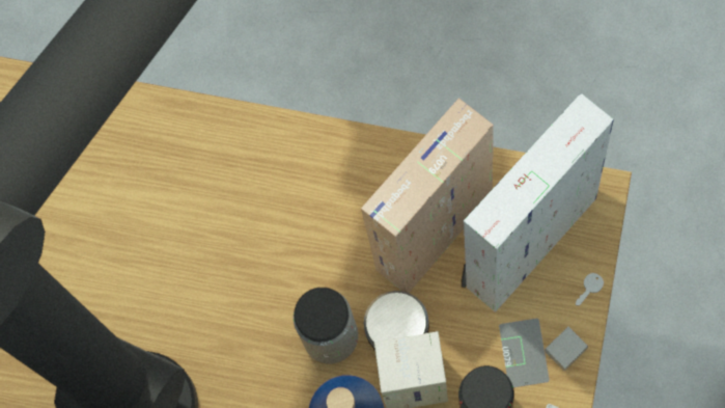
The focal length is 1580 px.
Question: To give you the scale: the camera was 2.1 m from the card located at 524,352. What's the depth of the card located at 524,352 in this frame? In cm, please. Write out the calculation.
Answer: Distance: about 210.0 cm (your figure)
There's nothing to calculate: the depth is 210.0 cm.
